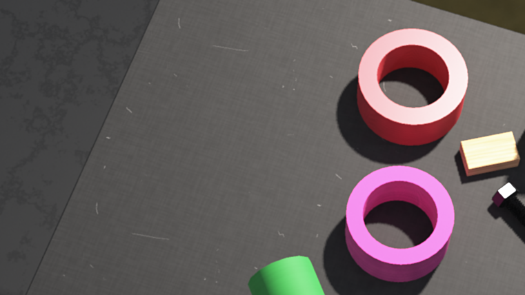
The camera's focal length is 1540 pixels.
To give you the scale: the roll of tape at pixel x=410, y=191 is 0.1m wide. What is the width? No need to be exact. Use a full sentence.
Width-wise, the roll of tape at pixel x=410, y=191 comes in at 0.1m.
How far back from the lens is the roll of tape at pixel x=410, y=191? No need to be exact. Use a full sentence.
In camera coordinates, the roll of tape at pixel x=410, y=191 has a depth of 1.5m.
